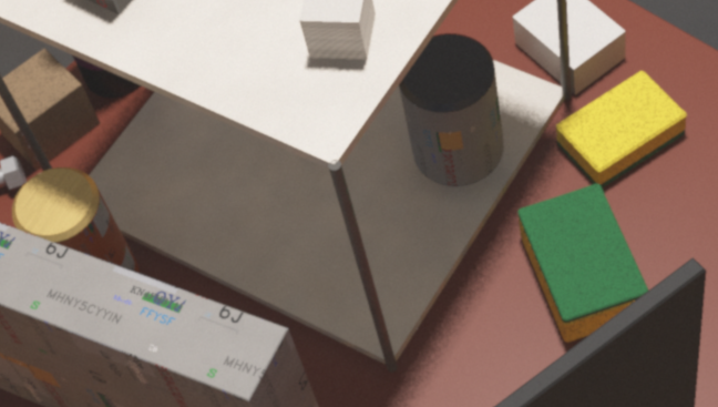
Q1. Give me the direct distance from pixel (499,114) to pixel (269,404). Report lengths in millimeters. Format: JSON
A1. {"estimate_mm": 331}

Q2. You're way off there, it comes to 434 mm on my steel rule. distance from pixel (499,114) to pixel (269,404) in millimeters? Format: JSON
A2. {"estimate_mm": 434}

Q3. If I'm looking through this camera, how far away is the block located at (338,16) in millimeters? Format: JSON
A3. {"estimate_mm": 1267}

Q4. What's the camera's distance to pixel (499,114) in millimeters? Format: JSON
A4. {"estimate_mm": 1597}

